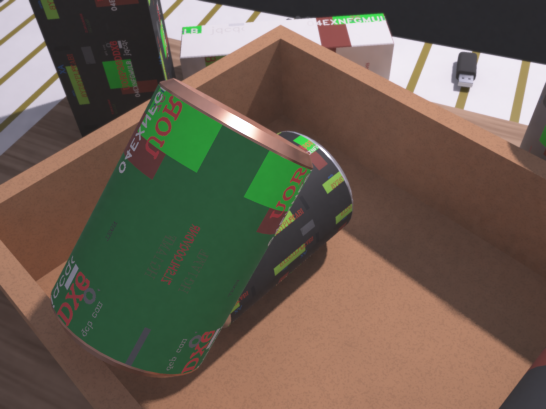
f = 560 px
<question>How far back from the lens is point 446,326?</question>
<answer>13.1 inches.</answer>
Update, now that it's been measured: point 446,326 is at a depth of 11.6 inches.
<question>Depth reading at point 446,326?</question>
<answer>11.6 inches.</answer>
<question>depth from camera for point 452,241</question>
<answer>13 inches.</answer>
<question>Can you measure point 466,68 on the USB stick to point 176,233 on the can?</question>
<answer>12.7 inches.</answer>
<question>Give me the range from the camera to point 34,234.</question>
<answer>12 inches.</answer>
